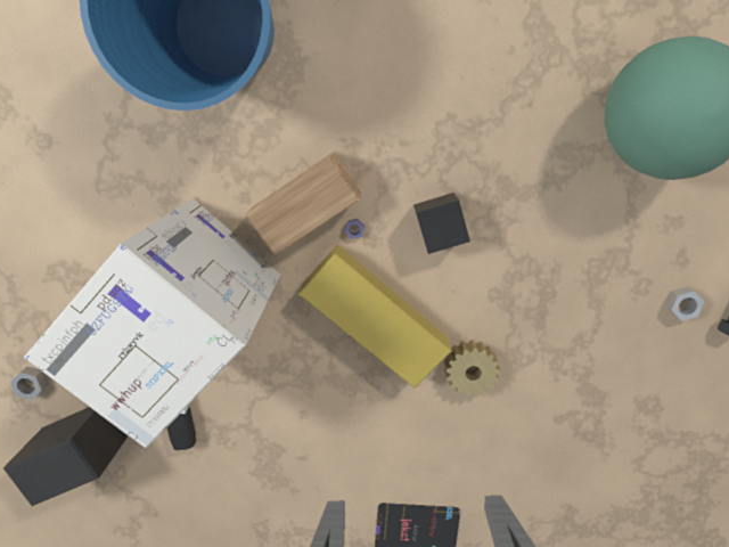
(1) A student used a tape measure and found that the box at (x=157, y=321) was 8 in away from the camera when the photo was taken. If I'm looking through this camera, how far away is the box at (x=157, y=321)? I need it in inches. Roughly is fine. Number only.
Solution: 8
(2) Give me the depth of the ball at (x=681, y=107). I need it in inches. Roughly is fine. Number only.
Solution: 8
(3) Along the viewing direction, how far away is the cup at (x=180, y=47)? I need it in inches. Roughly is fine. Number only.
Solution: 10
